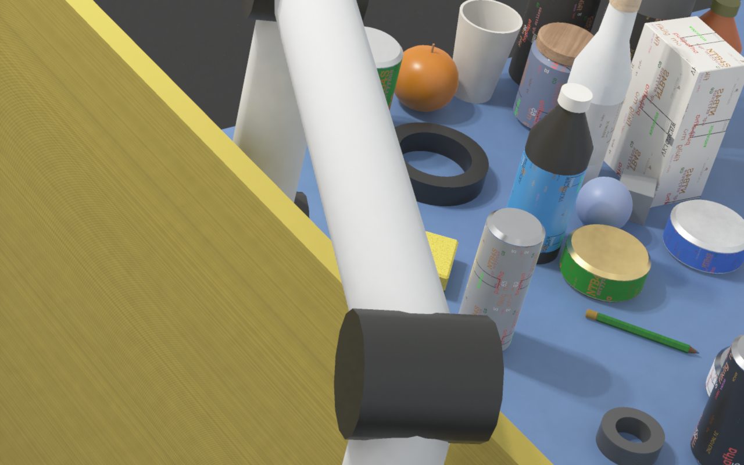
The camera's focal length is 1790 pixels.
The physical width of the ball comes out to 0.05 m.
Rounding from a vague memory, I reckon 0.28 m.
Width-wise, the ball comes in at 0.05 m.
